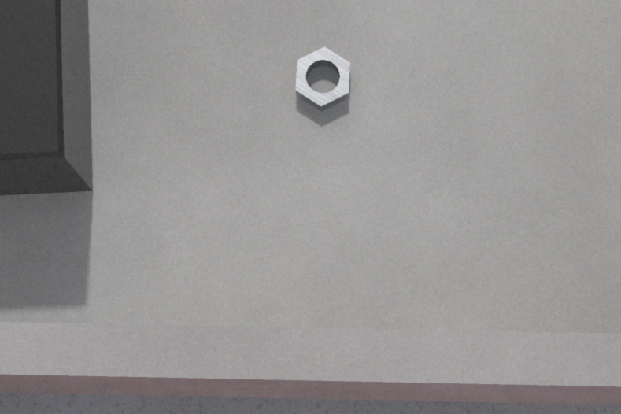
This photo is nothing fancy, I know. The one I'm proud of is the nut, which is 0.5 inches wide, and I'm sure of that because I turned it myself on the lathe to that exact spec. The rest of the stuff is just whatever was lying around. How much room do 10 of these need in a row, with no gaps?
5 inches
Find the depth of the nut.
about 18.4 inches
